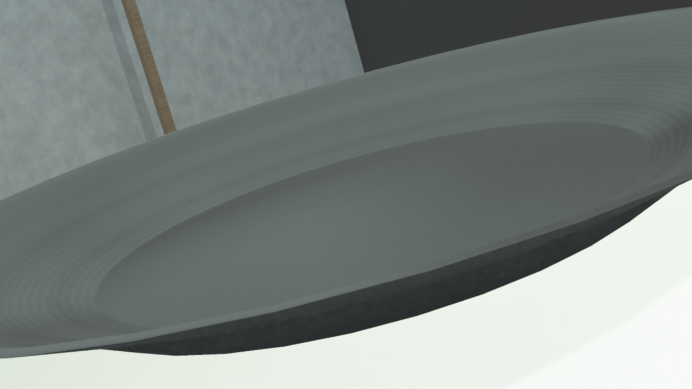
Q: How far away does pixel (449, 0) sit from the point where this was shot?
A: 417.1 cm.
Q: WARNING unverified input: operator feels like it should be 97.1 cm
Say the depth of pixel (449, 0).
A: 417.1 cm.
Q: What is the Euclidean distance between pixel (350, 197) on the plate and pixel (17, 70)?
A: 320.6 cm.
